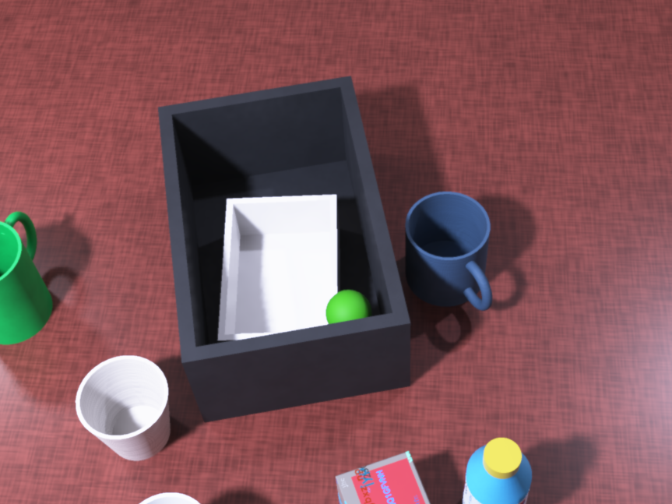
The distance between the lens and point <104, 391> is 37.9 inches.
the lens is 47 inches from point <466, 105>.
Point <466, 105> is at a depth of 47 inches.
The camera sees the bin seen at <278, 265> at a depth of 42.4 inches.
